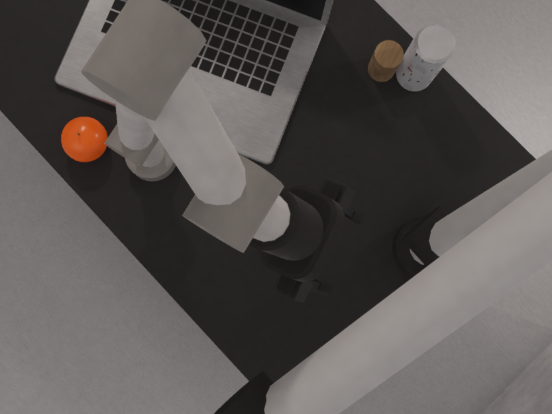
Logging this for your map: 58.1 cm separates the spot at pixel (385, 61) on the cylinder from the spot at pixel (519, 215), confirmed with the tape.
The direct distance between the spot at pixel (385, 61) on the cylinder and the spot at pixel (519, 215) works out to 58.1 cm.
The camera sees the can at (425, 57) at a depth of 101.8 cm.
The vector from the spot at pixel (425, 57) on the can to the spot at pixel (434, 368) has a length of 99.5 cm.
